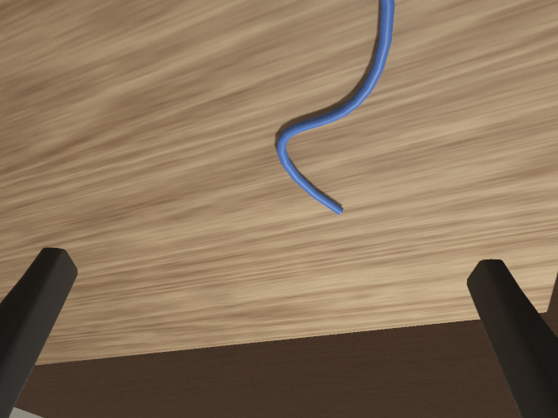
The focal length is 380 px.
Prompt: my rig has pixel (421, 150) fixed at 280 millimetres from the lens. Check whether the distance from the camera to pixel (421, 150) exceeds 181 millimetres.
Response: yes

